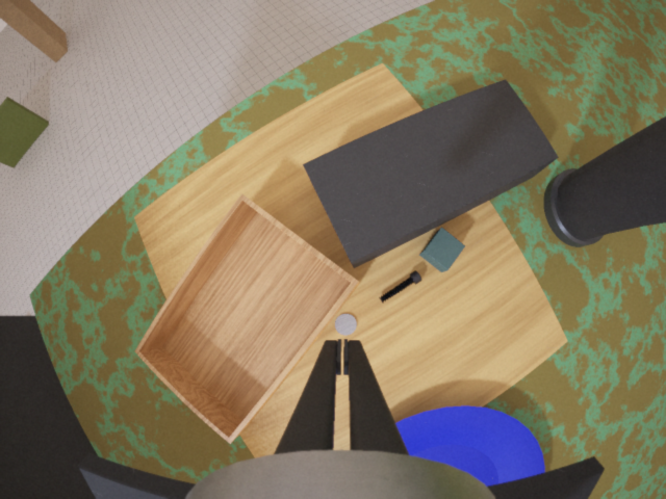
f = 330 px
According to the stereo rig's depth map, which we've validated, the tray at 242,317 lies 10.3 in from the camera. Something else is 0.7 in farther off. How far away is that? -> 11 in
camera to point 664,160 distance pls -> 4 in
